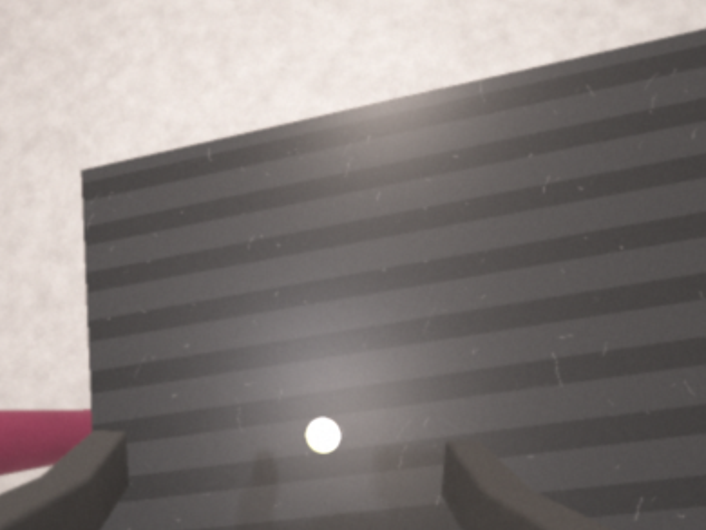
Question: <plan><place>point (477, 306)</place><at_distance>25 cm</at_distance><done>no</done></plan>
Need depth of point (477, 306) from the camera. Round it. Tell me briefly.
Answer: I'd say 31 cm.

